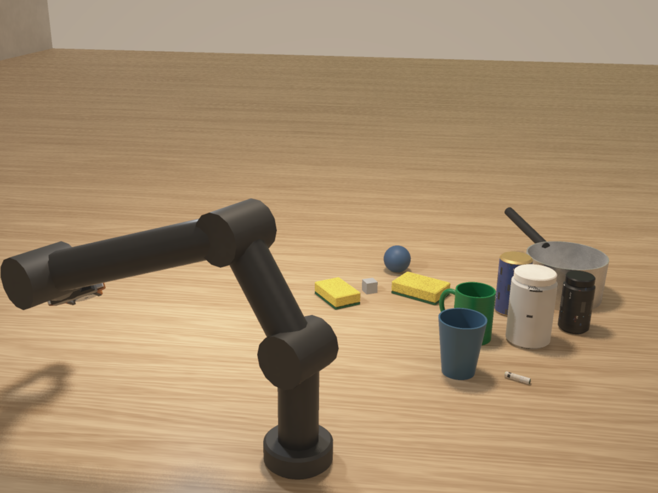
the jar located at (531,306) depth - 138 centimetres
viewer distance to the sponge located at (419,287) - 160 centimetres
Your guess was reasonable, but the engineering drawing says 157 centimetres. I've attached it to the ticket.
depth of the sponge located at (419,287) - 157 centimetres
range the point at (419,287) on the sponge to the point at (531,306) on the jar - 28 centimetres
